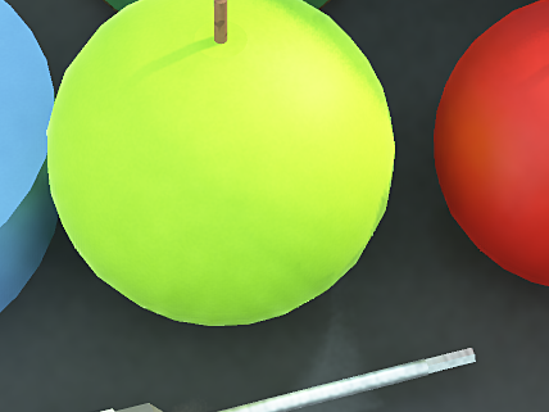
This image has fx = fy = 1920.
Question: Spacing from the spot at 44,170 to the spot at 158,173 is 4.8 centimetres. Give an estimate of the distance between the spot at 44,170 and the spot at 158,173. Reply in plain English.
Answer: It's 4.8 centimetres, as stated.

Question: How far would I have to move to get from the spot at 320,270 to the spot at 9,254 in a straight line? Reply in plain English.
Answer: It comes to 6.5 centimetres.

